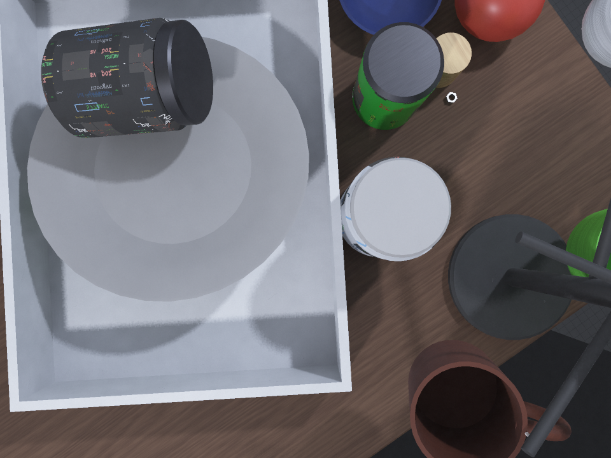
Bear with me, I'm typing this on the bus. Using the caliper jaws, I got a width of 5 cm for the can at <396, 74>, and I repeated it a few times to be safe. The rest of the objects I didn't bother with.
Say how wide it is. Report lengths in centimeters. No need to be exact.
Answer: 5 cm.
